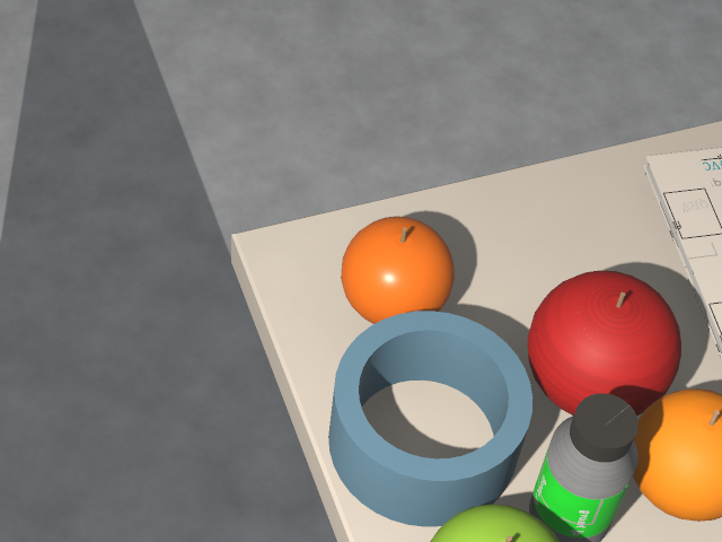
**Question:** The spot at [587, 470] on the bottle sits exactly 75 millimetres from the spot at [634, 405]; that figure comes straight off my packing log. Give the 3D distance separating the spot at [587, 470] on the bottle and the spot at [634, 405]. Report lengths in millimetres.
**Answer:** 75 millimetres

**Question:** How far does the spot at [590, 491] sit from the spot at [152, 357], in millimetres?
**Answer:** 1094 millimetres

